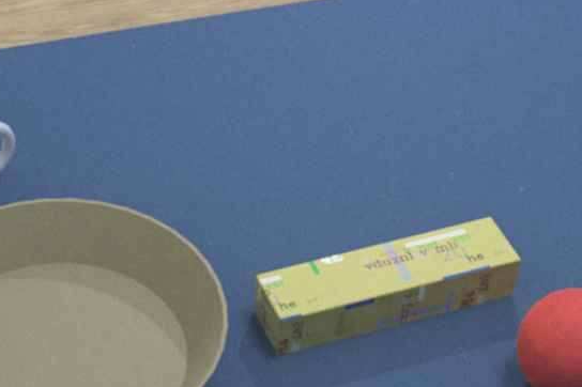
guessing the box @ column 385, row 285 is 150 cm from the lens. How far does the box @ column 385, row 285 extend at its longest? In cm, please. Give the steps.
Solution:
Depth: about 116.2 cm
Opposite edges: (258, 317), (516, 253)
Size in the image = sqrt((516 - 258)^2 + (317 - 253)^2) = 266 px
Focal length: about 1630 px
Real size = depth * size in the image / focal length = 116.2 * 266 / 1630 = 19.0 cm
